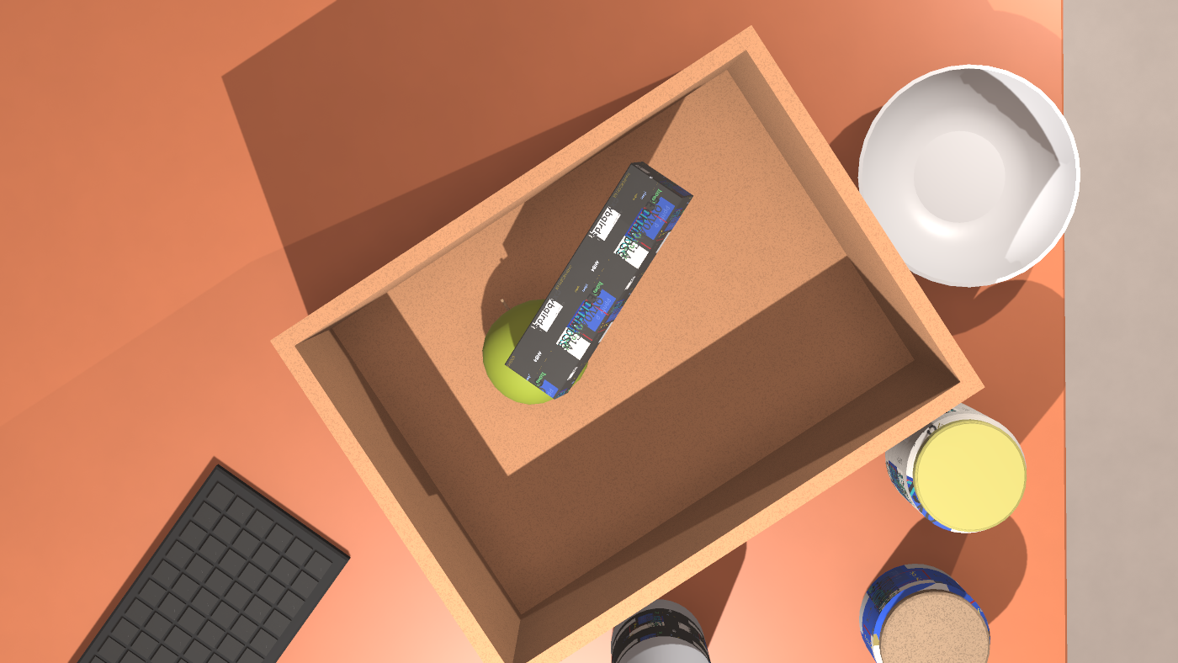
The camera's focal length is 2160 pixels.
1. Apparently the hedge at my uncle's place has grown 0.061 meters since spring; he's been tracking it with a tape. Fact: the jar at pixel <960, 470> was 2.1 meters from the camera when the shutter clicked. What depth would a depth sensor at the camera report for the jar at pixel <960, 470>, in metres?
2.1 meters
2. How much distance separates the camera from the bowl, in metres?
Around 2.3 meters
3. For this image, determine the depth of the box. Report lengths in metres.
Around 2.1 meters
